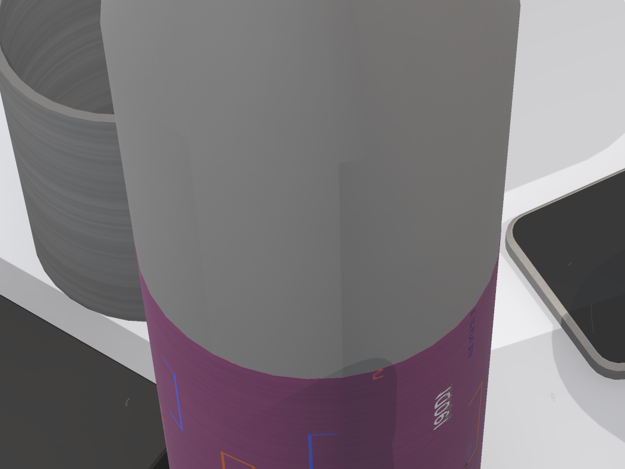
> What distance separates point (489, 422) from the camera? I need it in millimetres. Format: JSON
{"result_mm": 628}
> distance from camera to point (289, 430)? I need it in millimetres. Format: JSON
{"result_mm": 475}
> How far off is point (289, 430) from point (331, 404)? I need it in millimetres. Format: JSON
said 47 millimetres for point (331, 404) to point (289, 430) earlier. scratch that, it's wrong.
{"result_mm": 16}
